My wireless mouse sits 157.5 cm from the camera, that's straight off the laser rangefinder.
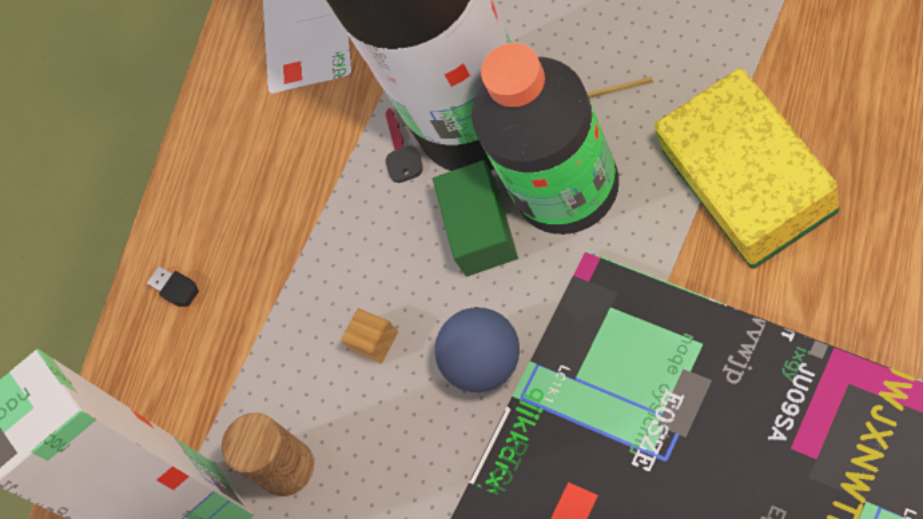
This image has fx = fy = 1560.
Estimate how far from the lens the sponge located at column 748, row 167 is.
85.8 cm
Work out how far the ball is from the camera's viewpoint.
82.9 cm
